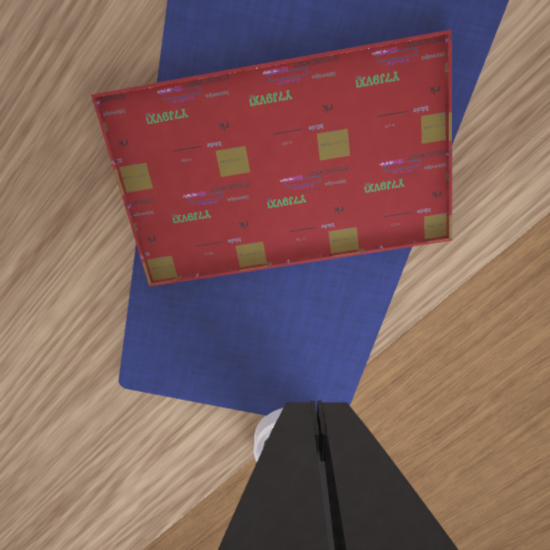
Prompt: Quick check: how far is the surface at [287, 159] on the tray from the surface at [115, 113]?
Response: 140 millimeters

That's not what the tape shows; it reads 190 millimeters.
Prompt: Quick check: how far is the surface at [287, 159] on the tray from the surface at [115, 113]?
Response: 190 millimeters

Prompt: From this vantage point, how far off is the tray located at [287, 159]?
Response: 497 millimeters

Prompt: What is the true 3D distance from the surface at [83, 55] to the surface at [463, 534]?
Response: 2818 millimeters

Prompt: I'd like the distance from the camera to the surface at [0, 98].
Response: 477 millimeters

